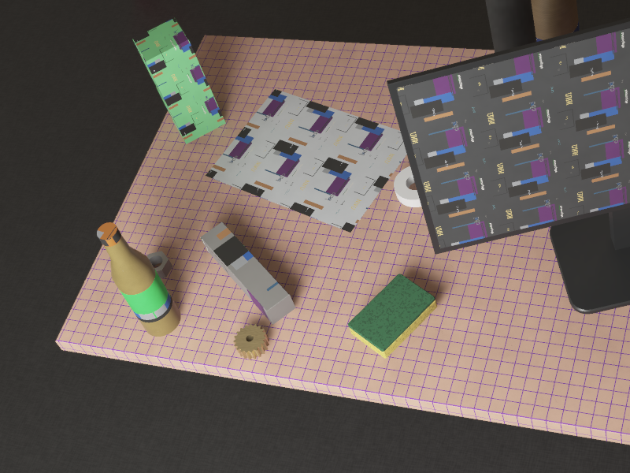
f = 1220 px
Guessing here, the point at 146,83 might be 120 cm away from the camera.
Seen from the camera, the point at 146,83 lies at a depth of 313 cm.
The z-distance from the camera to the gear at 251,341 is 179 cm.
